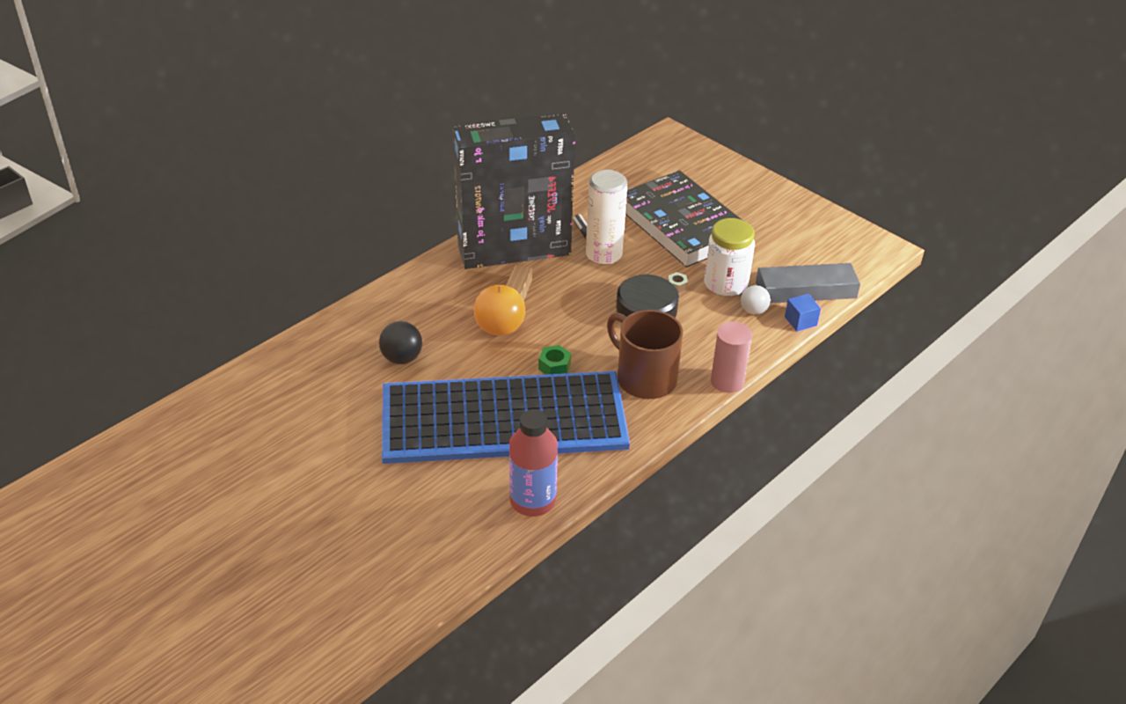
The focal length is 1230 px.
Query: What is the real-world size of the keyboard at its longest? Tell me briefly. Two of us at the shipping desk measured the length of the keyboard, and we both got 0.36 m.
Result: 0.36 m.
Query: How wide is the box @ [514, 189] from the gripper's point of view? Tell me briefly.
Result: 0.2 m
